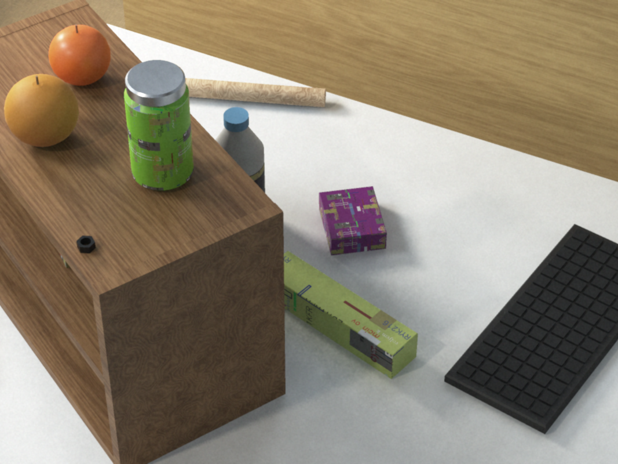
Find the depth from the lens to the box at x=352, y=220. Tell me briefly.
About 2 metres from the camera.
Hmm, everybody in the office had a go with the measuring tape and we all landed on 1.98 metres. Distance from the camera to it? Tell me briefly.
That's given as 1.98 metres.
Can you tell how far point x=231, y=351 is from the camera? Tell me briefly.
It's 1.72 metres away.
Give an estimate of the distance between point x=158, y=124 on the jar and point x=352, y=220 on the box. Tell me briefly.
0.45 metres
